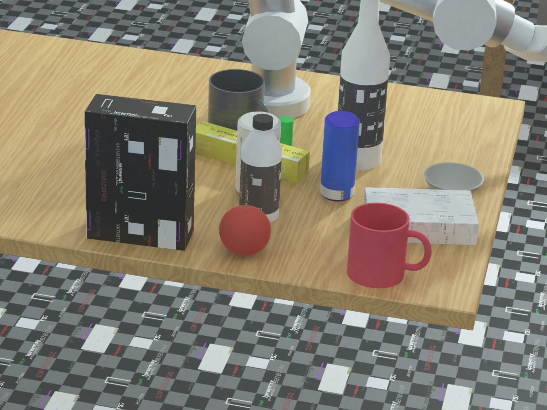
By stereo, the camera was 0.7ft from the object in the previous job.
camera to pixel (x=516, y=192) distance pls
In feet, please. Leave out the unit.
13
